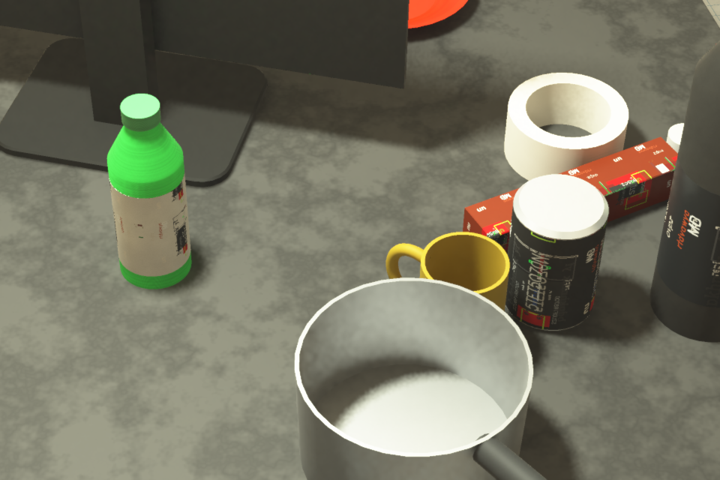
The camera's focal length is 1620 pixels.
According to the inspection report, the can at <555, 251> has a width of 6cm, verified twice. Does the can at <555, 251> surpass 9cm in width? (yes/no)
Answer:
no
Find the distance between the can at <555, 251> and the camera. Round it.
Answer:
It's 103cm away.
